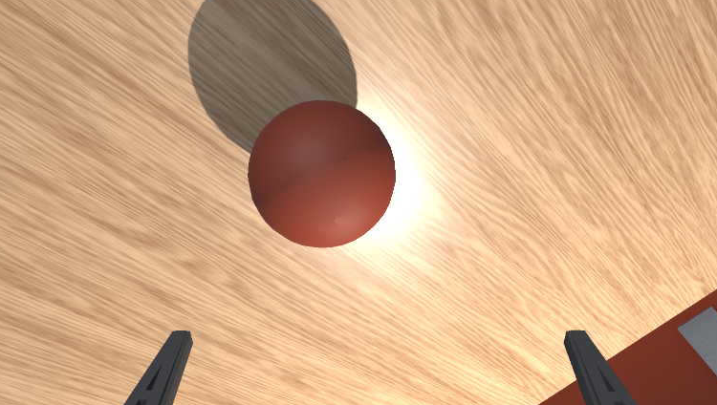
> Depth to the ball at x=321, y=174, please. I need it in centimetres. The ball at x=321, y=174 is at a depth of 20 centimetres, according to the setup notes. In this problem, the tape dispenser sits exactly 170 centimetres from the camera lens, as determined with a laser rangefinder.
20 centimetres
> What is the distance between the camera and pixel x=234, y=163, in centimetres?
roughly 24.8 centimetres
